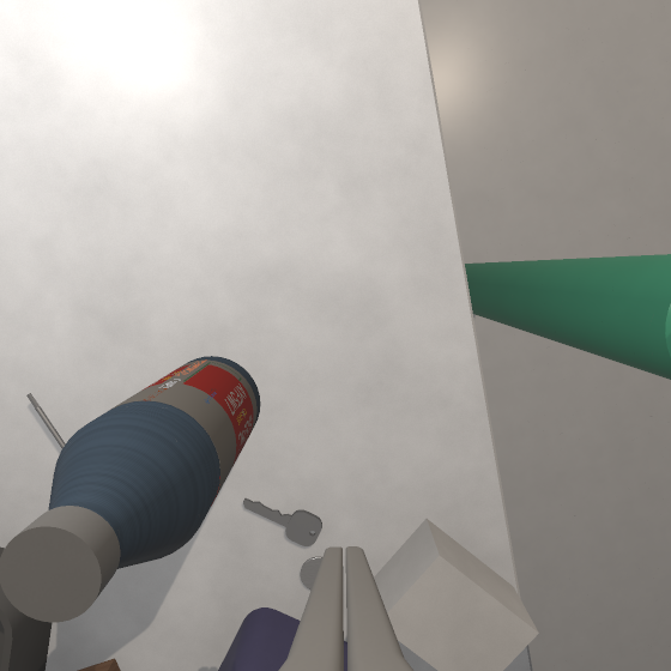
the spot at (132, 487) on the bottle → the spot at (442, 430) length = 216mm
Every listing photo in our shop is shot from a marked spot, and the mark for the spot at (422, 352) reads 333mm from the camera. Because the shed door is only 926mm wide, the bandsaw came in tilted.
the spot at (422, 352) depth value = 333mm
